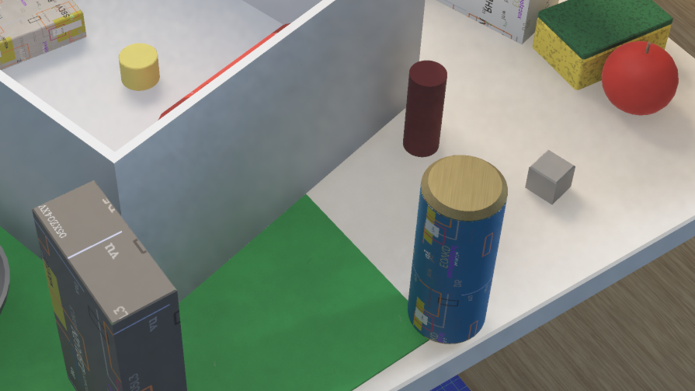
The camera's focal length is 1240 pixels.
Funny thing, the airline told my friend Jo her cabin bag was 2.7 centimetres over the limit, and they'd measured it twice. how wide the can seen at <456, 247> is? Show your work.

Depth: about 77.1 cm
Endpoints: (413, 244), (496, 254)
Size in the image = sqrt((496 - 413)^2 + (254 - 244)^2) = 84 px
True size = depth * size in the image / focal length = 77.1 * 84 / 1240 = 5.2 cm
